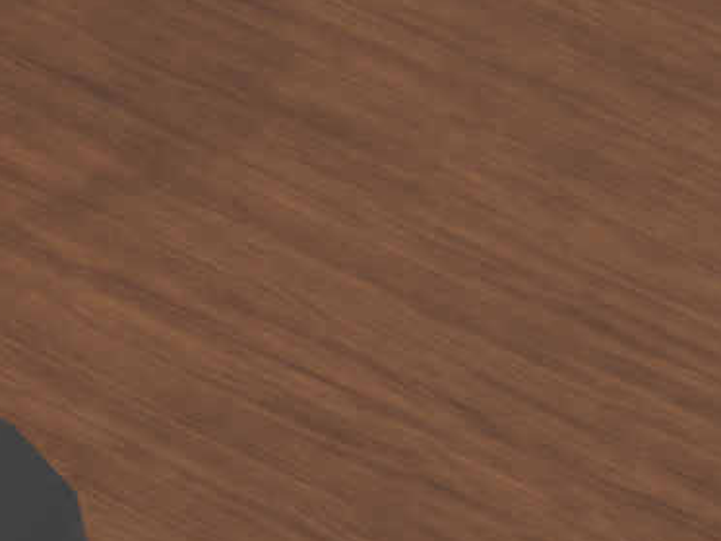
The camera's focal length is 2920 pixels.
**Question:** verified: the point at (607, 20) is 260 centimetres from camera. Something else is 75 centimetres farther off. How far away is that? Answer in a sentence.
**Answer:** It works out to 335 centimetres.

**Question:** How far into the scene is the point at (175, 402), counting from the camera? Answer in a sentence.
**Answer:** The range from the camera to the point at (175, 402) is 213.5 centimetres.

